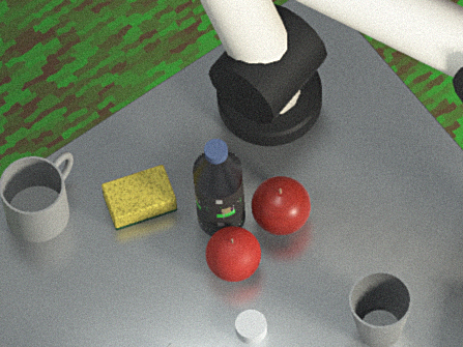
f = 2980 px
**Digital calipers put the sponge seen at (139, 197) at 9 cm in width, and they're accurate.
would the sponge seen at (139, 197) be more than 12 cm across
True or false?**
False.

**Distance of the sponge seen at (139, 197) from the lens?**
The depth is 404 cm.

